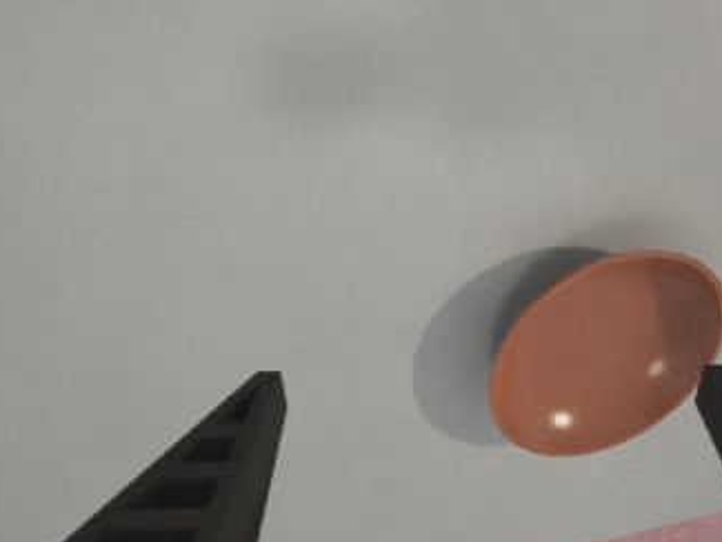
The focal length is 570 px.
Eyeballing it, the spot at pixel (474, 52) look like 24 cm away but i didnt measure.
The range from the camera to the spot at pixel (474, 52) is 18 cm.
